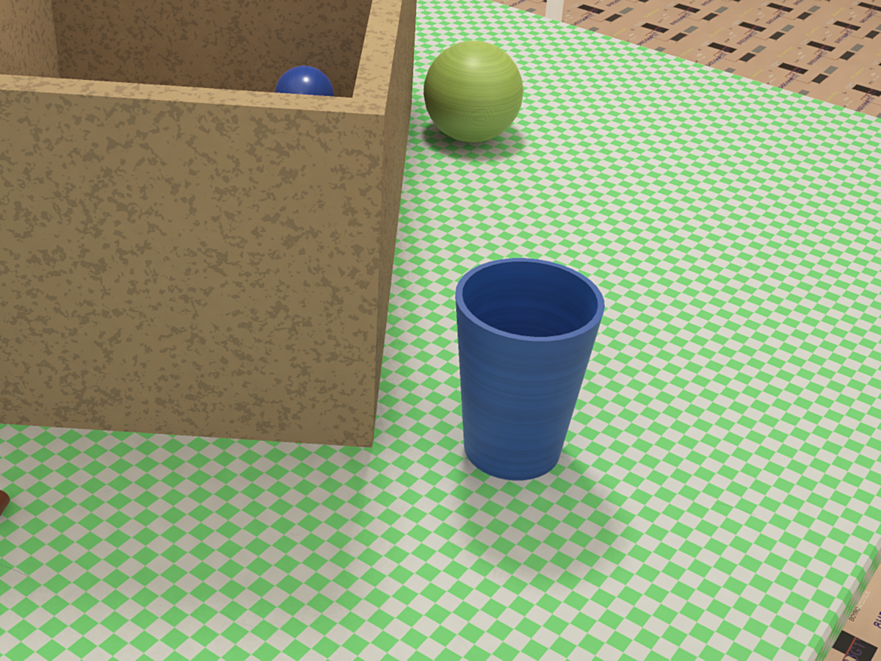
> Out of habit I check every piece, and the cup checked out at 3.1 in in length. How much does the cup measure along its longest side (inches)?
3.1 in
